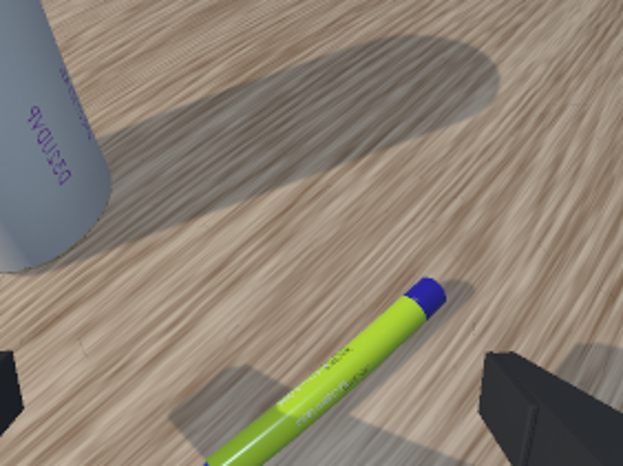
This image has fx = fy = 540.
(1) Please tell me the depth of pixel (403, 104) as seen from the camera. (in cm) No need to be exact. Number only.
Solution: 21
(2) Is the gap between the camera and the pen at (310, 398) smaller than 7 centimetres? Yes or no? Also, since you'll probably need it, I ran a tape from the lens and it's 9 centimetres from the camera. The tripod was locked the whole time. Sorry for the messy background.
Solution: no
